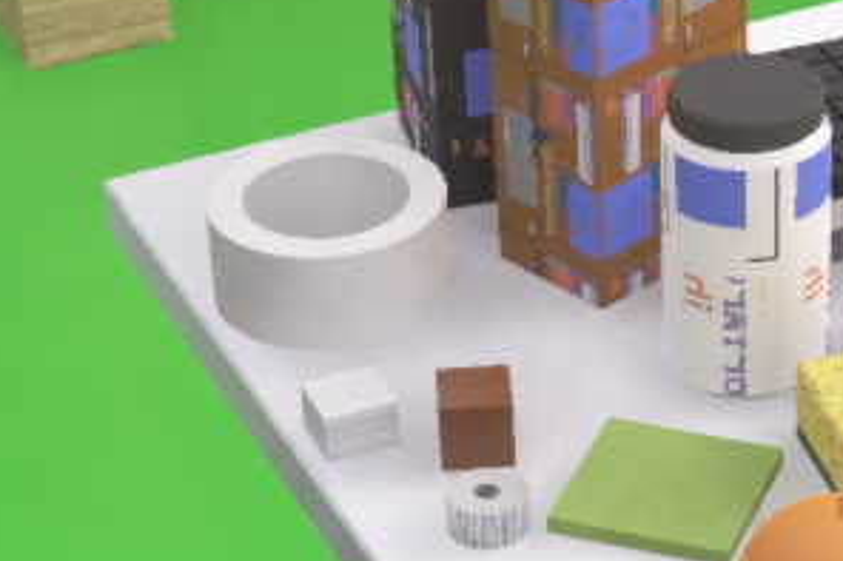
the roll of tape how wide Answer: 0.11 metres
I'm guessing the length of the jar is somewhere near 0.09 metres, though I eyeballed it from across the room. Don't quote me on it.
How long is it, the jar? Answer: 0.15 metres
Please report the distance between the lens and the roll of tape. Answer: 1.42 metres
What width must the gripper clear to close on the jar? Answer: 0.07 metres
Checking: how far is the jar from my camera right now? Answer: 1.34 metres
